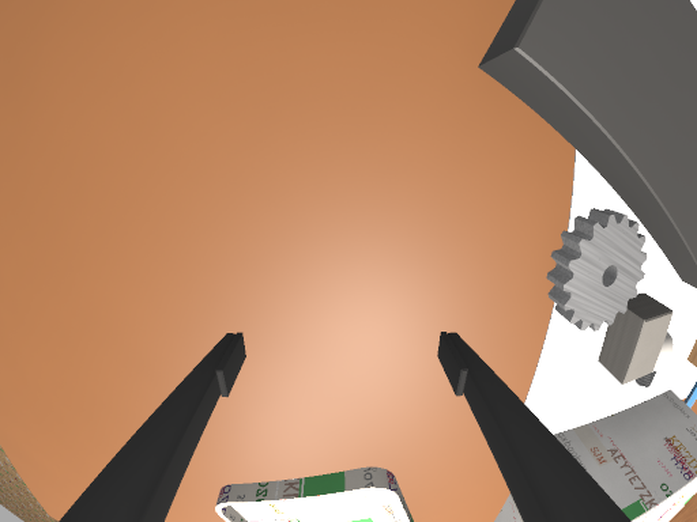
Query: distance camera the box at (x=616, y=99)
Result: 0.072 m
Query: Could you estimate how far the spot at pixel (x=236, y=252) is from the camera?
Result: 0.113 m
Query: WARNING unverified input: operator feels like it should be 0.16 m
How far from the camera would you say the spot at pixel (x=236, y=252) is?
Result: 0.113 m
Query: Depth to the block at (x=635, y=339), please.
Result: 0.108 m
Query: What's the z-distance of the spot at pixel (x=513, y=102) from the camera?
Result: 0.098 m
